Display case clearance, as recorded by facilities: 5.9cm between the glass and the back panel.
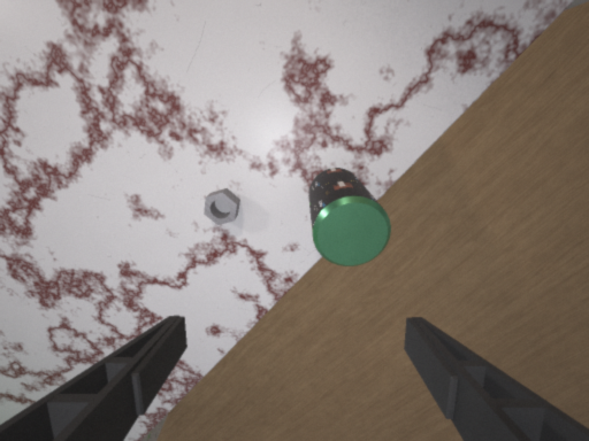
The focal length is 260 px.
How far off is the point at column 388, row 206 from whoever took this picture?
132.6cm
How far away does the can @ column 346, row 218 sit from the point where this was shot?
20.9cm
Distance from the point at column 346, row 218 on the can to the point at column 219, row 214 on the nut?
18.6cm
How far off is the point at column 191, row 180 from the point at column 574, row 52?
159.7cm
